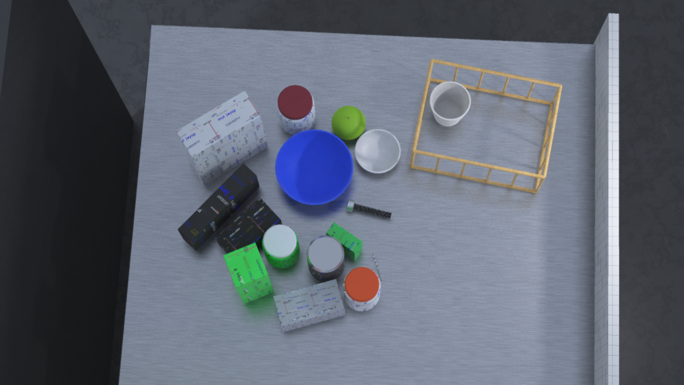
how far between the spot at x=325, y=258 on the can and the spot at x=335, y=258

0.02 m

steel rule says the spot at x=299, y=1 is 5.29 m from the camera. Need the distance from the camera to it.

5.29 m

